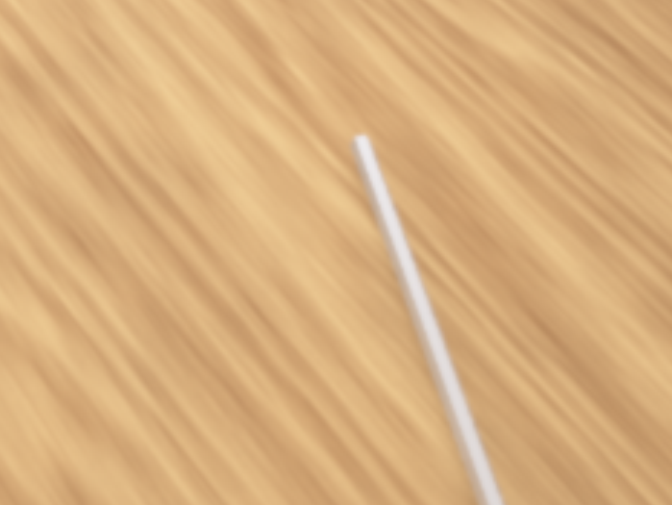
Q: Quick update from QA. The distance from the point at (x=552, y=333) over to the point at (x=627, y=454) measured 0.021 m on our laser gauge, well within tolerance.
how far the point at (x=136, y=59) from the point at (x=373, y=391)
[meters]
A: It comes to 0.075 m.
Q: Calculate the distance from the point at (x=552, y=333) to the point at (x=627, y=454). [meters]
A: 0.021 m, going by the figure you gave.
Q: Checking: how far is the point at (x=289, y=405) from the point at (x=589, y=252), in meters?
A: It comes to 0.053 m.
